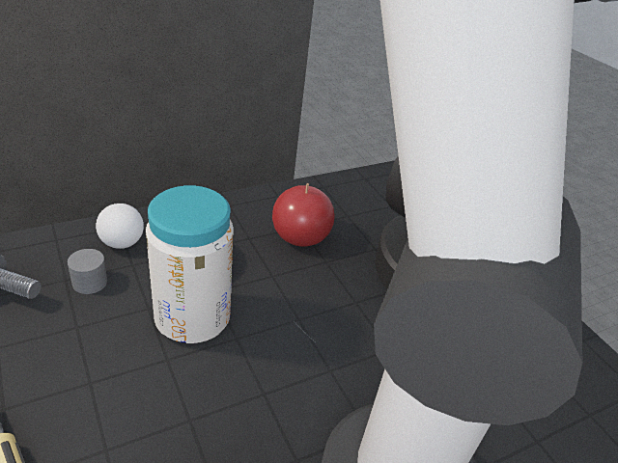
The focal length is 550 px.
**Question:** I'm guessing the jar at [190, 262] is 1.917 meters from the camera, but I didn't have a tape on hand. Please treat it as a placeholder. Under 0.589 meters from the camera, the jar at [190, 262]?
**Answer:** Yes.

